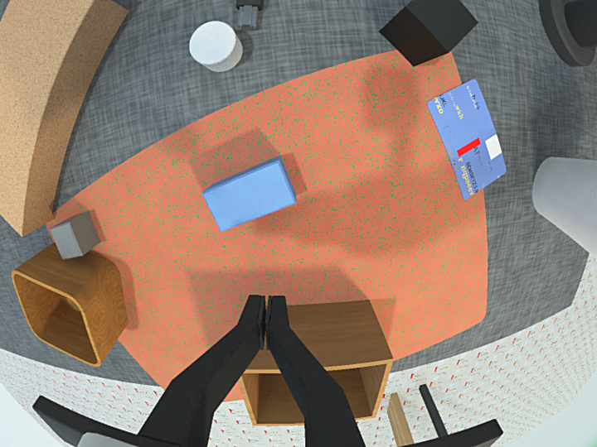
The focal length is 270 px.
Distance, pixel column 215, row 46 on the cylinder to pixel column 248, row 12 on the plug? 35 millimetres
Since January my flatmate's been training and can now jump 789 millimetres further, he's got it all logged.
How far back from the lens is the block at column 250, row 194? 162 millimetres
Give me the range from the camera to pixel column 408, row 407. 1447 millimetres
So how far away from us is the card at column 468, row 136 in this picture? 178 millimetres
